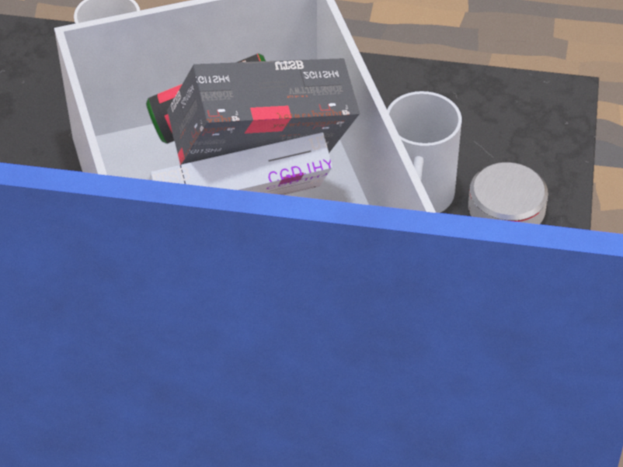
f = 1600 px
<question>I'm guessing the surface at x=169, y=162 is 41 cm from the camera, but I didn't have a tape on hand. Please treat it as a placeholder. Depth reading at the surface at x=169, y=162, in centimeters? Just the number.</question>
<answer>181.7</answer>
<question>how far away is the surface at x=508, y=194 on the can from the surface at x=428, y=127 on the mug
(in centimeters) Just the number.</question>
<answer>11.6</answer>
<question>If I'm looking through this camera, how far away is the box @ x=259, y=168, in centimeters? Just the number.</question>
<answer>161.8</answer>
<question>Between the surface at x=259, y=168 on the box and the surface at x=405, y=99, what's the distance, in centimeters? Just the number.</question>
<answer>20.6</answer>
